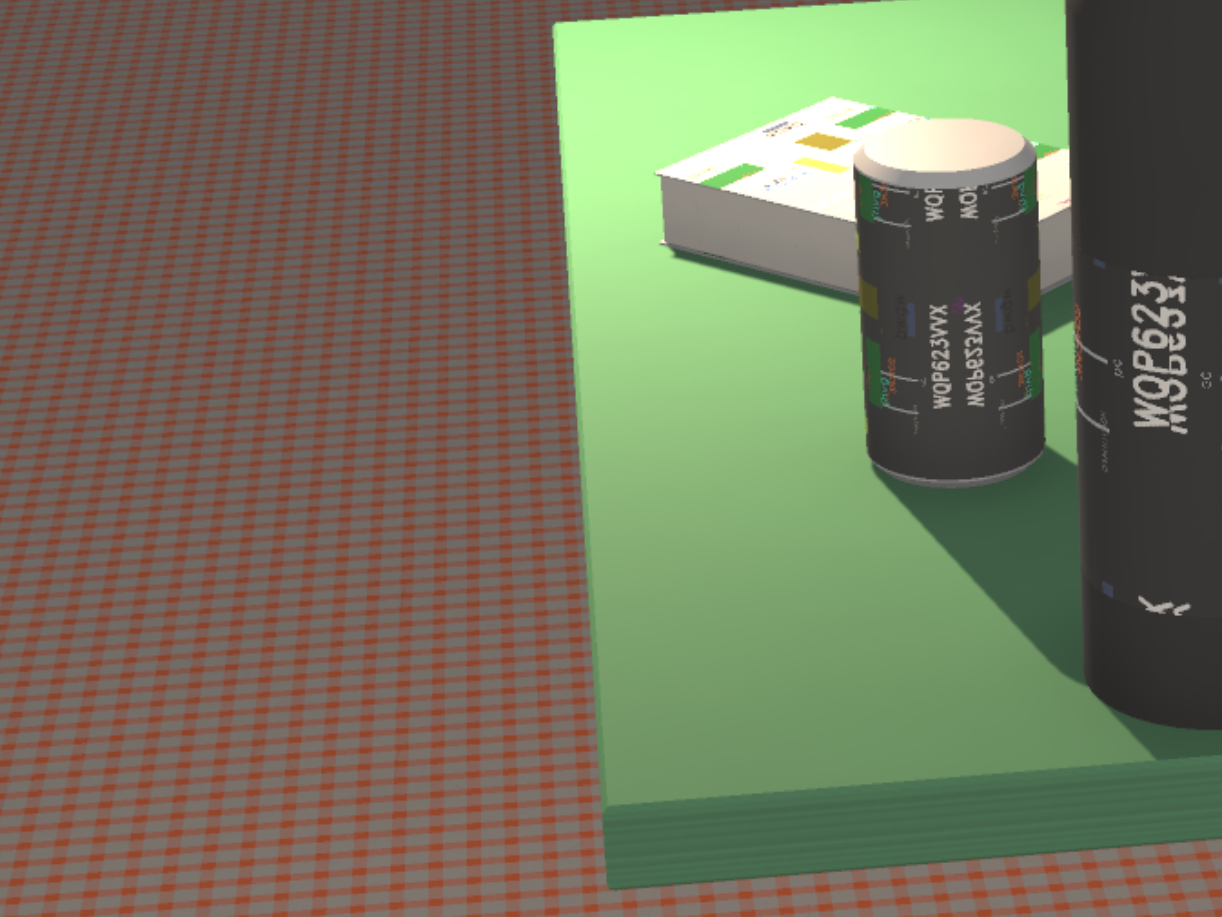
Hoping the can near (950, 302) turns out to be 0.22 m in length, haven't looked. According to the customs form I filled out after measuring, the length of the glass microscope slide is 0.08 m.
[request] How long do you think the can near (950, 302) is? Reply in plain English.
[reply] It comes to about 0.13 m.
